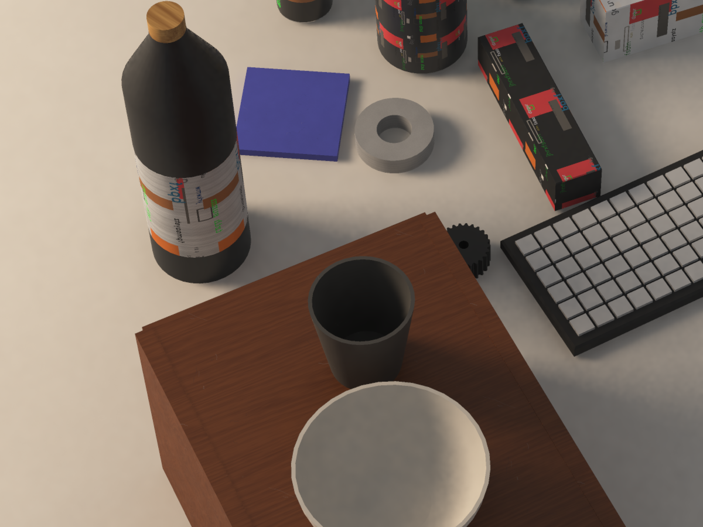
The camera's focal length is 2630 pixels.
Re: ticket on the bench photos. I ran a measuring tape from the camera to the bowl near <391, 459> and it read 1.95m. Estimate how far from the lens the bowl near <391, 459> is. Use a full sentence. The distance from the camera to the bowl near <391, 459> is 1.95m.
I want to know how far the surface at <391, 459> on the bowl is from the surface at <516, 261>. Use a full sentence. The direct distance between the surface at <391, 459> on the bowl and the surface at <516, 261> works out to 0.38m.
